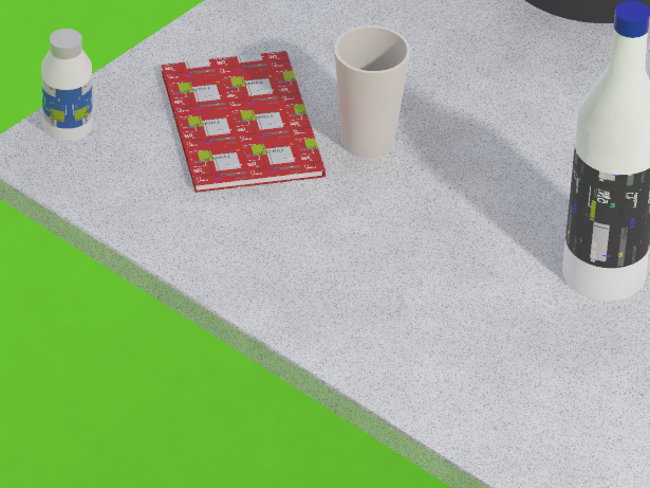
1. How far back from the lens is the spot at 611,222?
around 3.07 m
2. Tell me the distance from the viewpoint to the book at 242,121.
around 3.29 m
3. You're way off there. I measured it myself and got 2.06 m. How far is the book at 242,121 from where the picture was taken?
2.06 m
